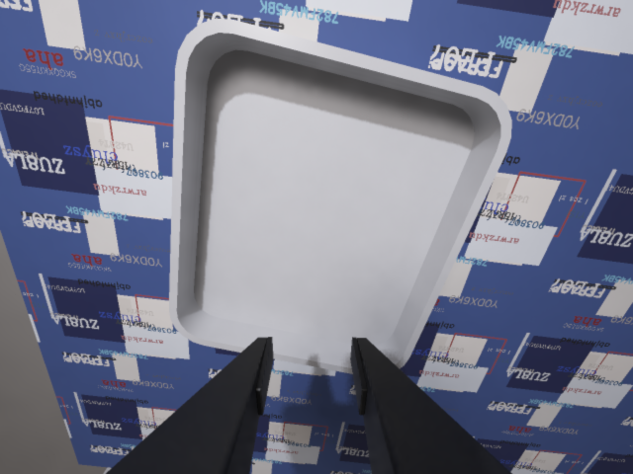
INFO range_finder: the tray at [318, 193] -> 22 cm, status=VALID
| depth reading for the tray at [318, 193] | 22 cm |
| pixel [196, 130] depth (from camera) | 19 cm |
